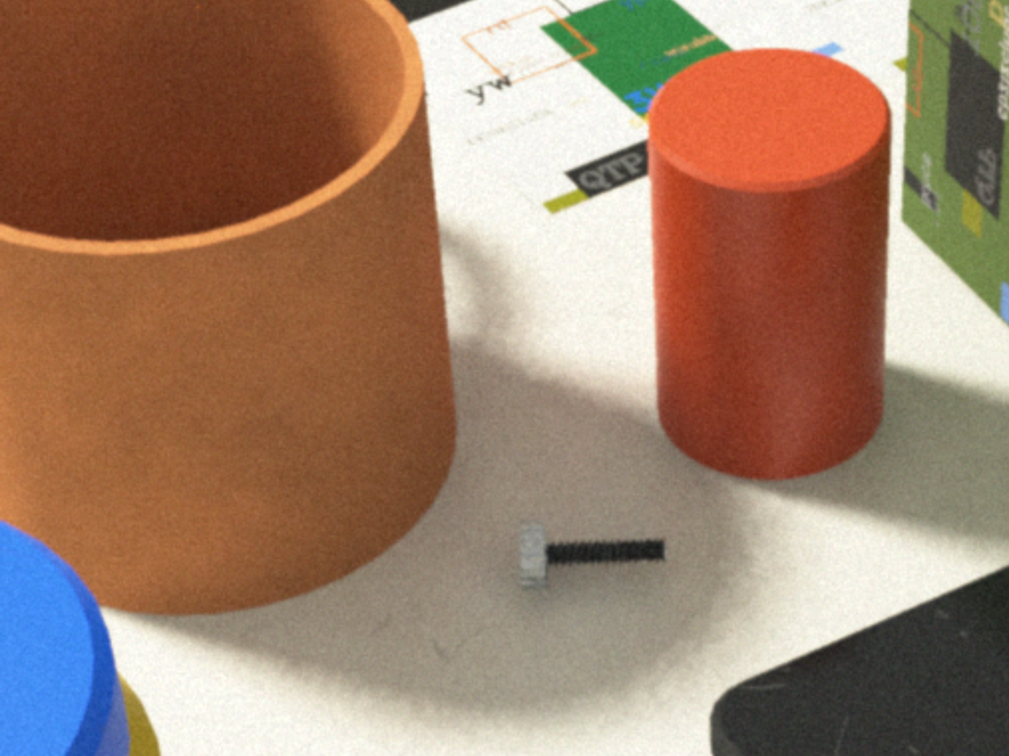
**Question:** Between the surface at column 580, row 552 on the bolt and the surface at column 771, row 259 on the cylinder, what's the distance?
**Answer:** 6 cm

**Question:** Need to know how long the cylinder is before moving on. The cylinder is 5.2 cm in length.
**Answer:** 5.2 cm

